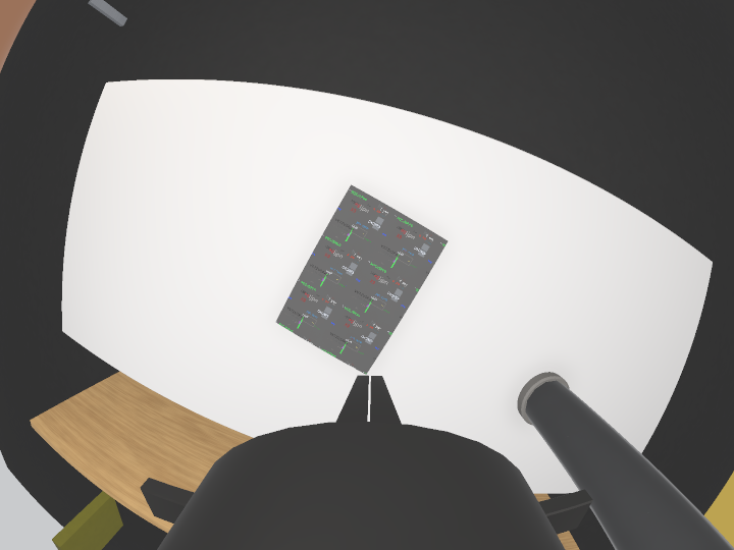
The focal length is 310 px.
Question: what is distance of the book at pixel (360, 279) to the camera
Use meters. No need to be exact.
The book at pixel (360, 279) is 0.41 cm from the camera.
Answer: About 0.41 meters, going by the photo. Is 0.41 cm a typo?

